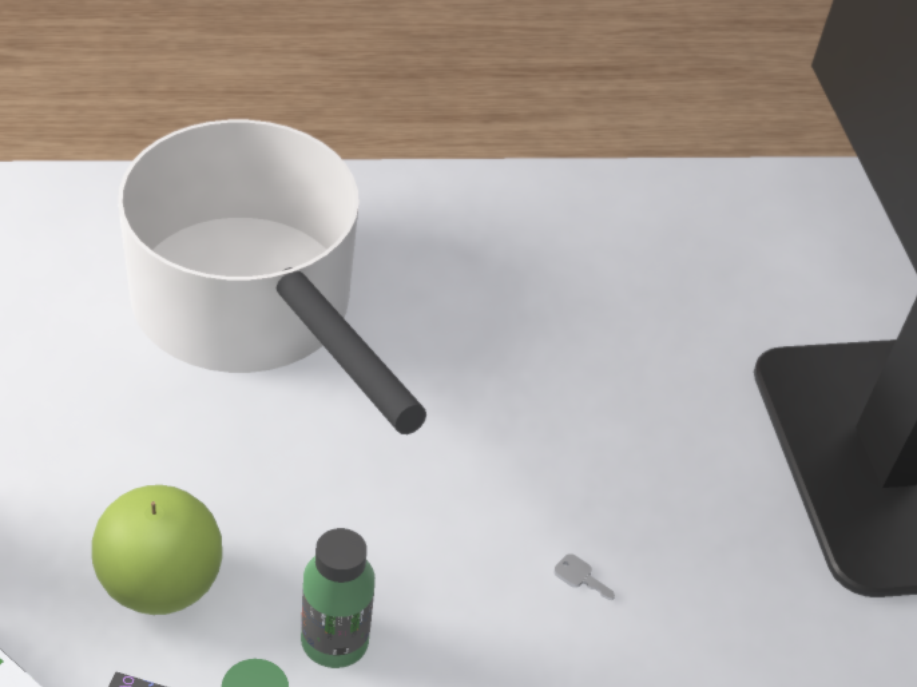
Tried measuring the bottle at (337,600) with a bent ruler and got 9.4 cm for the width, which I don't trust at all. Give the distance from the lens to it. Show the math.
Real span: about 4.2 cm
Opposite edges: (302, 595), (372, 601)
Span in pixels = sqrt((372 - 302)^2 + (601 - 595)^2) = 70 px
Focal length: about 1540 px
Depth = focal length * real span / span in pixels = 1540 * 4.2 / 70 = 92.4 cm
